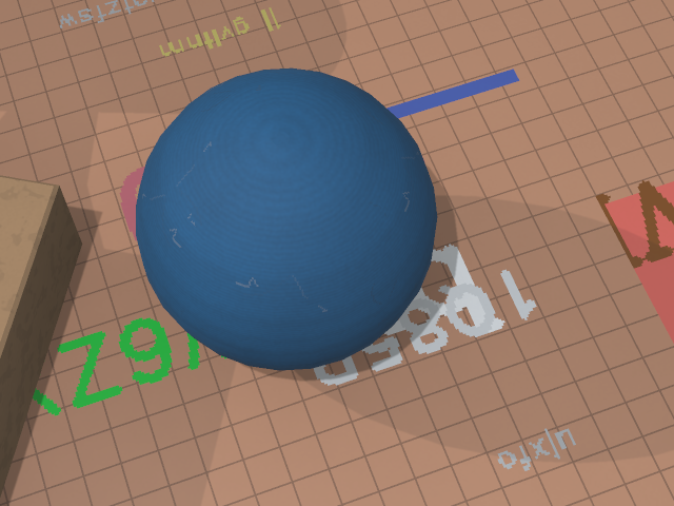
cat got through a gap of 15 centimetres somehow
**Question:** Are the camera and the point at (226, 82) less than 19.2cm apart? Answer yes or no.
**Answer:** No

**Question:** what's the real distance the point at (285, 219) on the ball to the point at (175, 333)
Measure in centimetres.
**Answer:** Around 6.3cm

